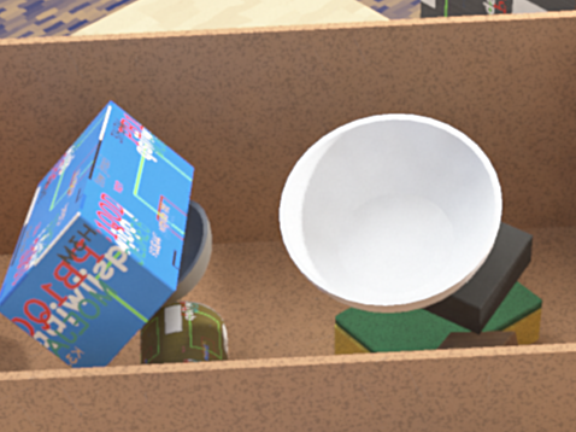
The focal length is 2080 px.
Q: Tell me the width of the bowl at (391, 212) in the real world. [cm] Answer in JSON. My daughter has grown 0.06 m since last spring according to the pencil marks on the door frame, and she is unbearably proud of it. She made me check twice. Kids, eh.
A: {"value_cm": 12}
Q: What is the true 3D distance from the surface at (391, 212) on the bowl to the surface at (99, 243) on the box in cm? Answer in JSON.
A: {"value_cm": 20.3}
